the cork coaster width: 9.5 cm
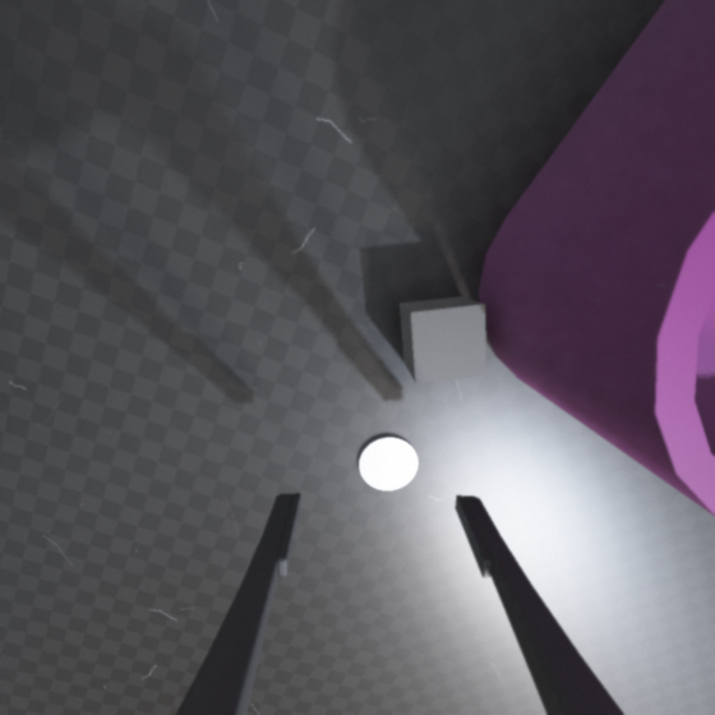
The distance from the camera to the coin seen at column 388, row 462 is 16.1 cm.
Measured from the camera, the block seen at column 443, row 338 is 12.4 cm away.
